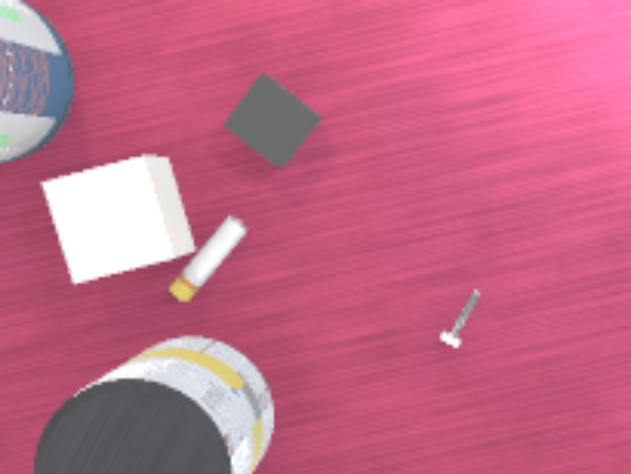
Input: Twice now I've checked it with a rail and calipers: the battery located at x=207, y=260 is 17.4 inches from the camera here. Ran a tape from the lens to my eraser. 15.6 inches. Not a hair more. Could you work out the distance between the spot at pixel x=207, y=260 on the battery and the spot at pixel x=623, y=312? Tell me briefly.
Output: 6.6 inches
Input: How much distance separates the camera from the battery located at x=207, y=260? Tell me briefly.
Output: The camera is 17.4 inches from the battery located at x=207, y=260.
